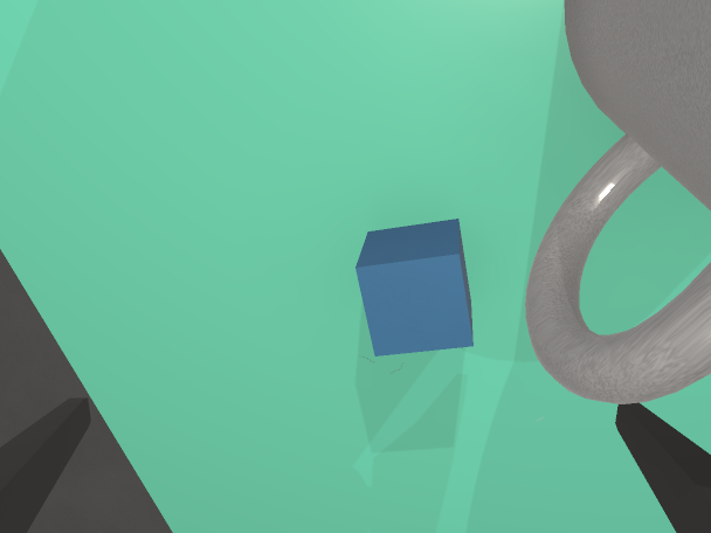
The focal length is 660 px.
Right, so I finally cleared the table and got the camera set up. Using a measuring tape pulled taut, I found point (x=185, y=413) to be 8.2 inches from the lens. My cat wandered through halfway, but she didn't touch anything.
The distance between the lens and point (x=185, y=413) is 8.2 inches.
